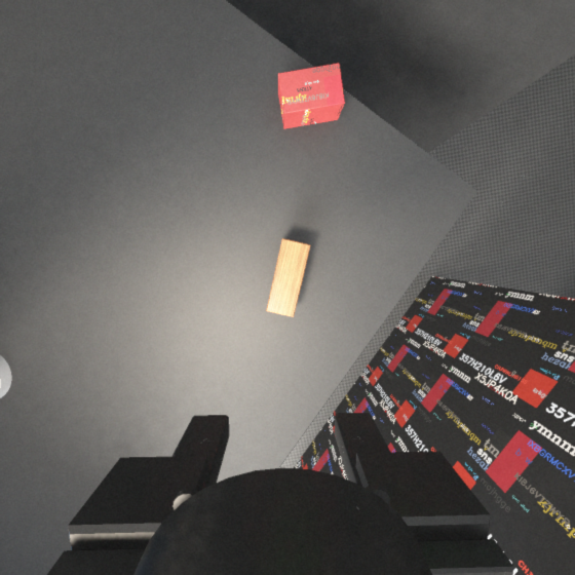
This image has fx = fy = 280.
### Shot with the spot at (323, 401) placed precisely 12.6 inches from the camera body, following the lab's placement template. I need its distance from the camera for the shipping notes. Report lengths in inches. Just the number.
12.6

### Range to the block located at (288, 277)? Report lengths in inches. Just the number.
10.3

